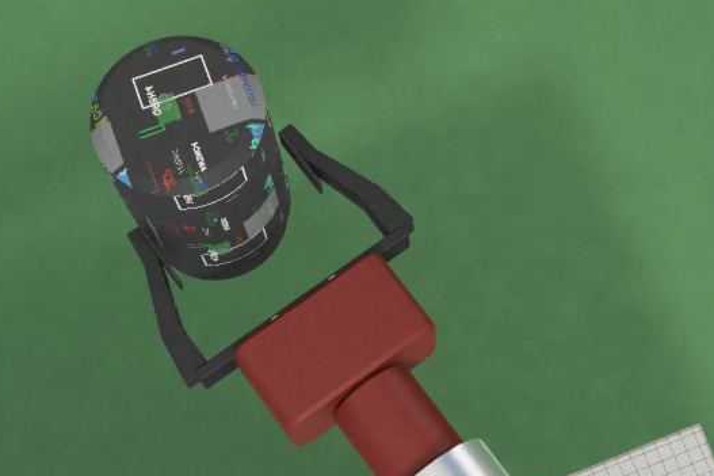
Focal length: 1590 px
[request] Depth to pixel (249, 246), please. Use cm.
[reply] Depth: 83.1 cm.
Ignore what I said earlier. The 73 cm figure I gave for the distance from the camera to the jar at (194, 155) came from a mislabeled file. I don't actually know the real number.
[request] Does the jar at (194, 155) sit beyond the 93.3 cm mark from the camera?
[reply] No.
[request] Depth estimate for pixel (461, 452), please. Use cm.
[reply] Roughly 73.4 cm.
